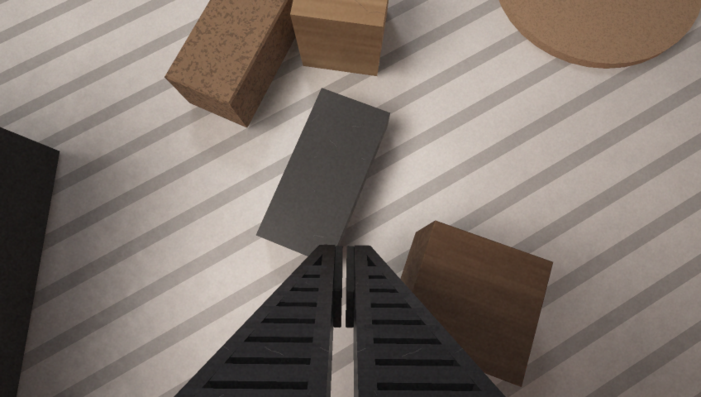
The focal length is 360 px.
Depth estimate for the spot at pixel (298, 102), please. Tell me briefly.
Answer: I'd say 16.1 centimeters.
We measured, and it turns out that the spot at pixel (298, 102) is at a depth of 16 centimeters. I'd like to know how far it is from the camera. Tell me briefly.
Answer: 16 centimeters, going by the figure you gave.
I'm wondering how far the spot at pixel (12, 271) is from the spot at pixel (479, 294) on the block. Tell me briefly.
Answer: 16.6 centimeters
